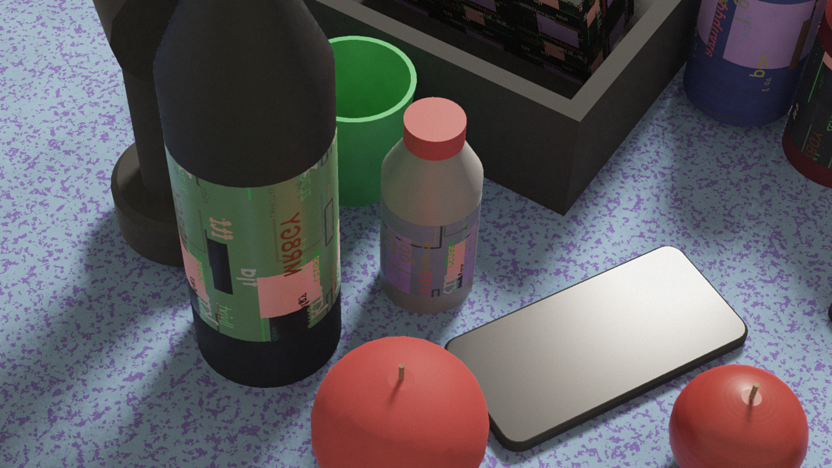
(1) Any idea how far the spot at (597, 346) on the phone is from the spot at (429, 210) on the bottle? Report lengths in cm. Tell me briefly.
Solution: roughly 11.9 centimetres
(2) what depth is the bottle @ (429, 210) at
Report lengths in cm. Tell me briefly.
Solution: Depth: 64.8 centimetres.
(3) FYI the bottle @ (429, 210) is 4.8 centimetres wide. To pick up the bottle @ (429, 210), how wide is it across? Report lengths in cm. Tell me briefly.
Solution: The stated value is 4.8 centimetres.
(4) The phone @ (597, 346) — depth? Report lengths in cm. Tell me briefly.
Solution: The depth is 66.6 centimetres.
